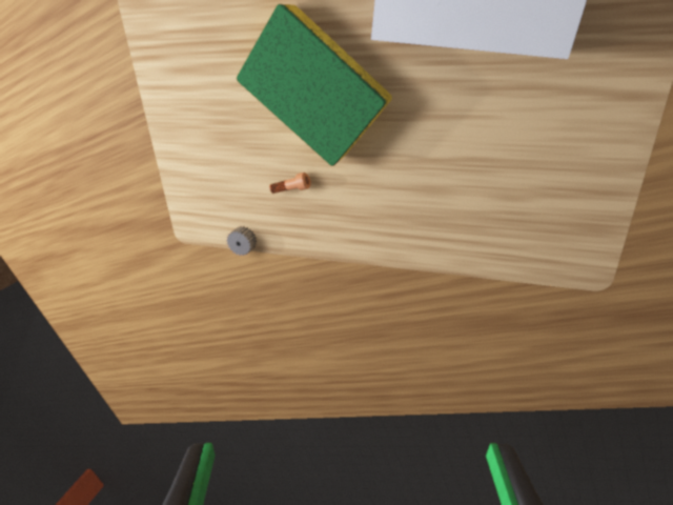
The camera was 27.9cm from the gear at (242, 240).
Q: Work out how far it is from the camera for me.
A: The camera is 27.9cm from the gear at (242, 240).
